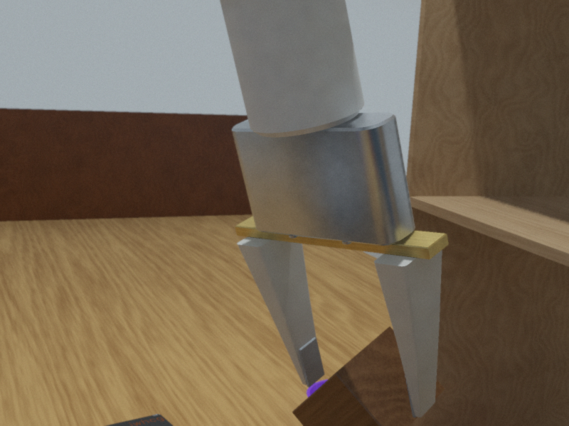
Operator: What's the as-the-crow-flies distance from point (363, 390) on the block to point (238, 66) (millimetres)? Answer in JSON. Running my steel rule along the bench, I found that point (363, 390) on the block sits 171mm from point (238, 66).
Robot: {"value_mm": 171}
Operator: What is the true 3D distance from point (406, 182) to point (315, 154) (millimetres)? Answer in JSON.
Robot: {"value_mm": 43}
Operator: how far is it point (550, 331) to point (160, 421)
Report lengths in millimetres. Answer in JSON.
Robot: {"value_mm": 360}
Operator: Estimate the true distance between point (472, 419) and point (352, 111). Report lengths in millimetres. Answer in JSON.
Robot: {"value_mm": 394}
